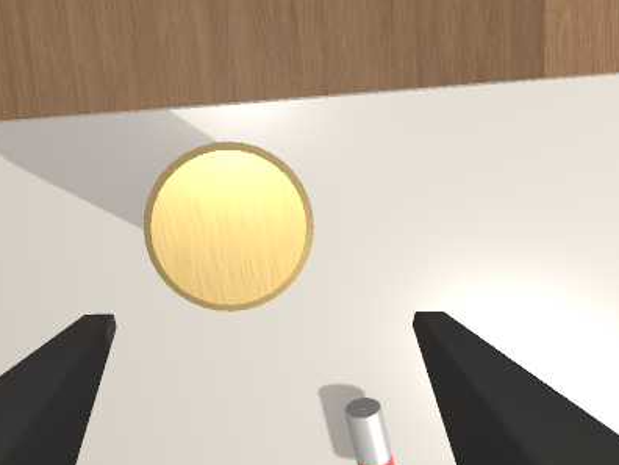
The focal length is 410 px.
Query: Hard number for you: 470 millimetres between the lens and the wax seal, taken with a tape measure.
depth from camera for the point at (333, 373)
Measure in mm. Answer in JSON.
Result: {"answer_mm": 305}
